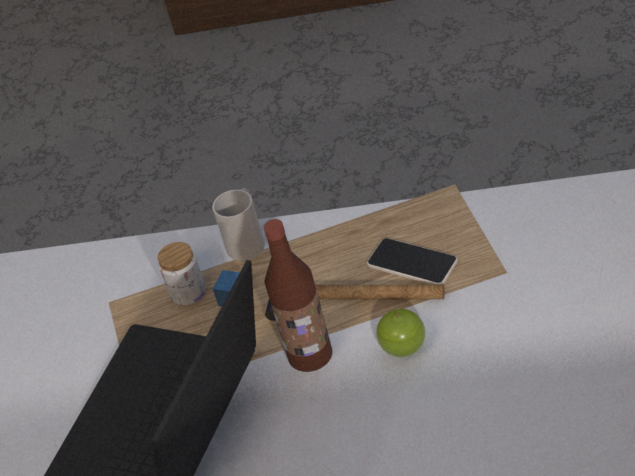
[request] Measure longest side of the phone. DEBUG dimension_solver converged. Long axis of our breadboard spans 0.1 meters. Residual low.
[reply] Approximately 0.15 meters.
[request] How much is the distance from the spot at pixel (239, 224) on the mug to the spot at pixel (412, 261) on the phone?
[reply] Approximately 0.31 meters.
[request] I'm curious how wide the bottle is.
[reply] Approximately 0.07 meters.
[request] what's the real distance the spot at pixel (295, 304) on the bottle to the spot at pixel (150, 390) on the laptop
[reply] Approximately 0.31 meters.
